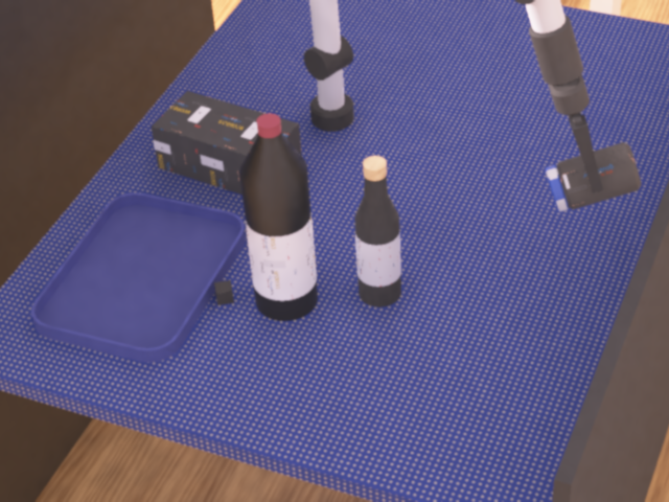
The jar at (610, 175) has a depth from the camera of 6.2 feet.
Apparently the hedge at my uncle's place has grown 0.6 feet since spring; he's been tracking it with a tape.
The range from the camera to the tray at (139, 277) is 6.8 feet.
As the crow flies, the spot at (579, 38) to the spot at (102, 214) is 2.9 feet.
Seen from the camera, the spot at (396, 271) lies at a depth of 6.4 feet.
